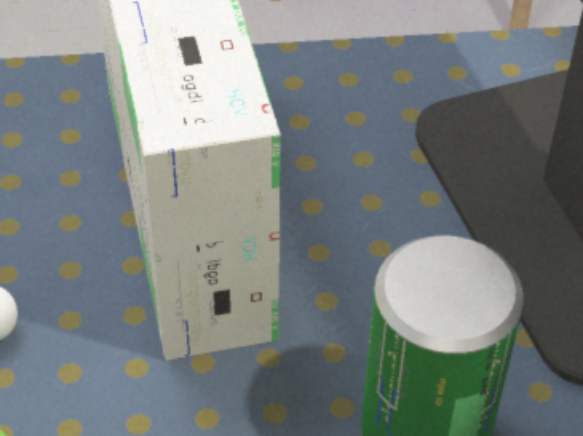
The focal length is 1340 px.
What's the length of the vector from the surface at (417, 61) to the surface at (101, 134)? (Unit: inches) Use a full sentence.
Going straight from the surface at (417, 61) to the surface at (101, 134) covers 8.2 in.
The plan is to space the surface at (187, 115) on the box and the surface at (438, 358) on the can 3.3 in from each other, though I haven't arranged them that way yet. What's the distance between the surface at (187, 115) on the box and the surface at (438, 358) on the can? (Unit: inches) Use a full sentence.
As the crow flies, the surface at (187, 115) on the box to the surface at (438, 358) on the can is 6.2 in.
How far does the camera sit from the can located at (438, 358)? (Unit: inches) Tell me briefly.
The depth of the can located at (438, 358) is 22.8 in.
